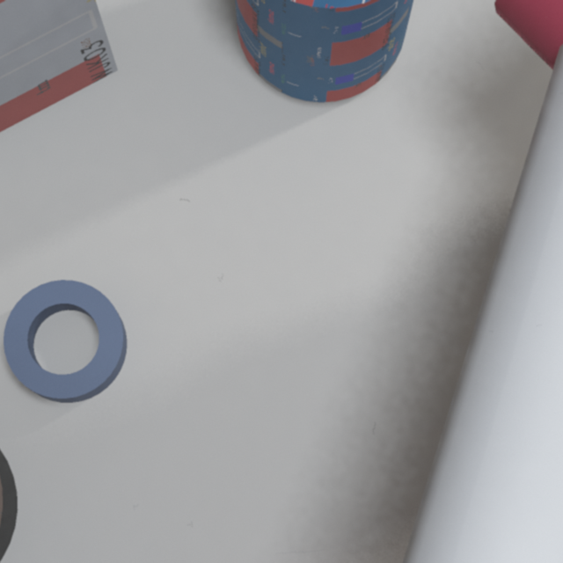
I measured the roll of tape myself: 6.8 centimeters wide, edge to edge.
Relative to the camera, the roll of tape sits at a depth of 86.4 centimeters.
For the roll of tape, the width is 6.8 centimeters.
